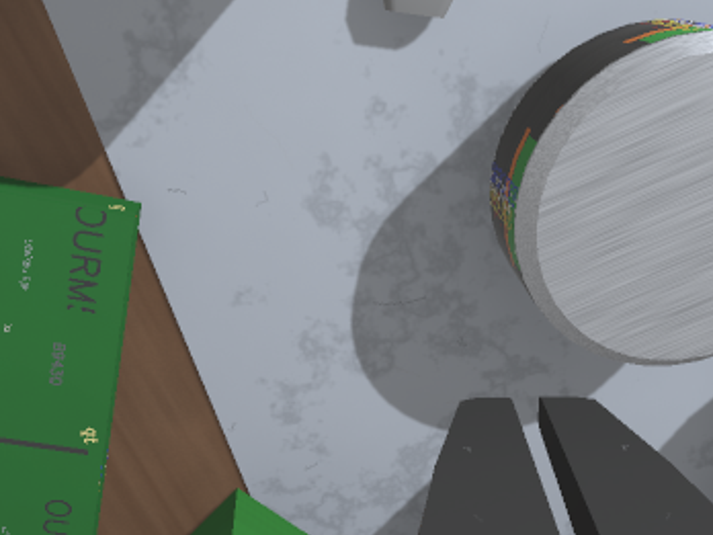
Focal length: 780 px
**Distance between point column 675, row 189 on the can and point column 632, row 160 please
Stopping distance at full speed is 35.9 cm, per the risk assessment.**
about 1.3 cm

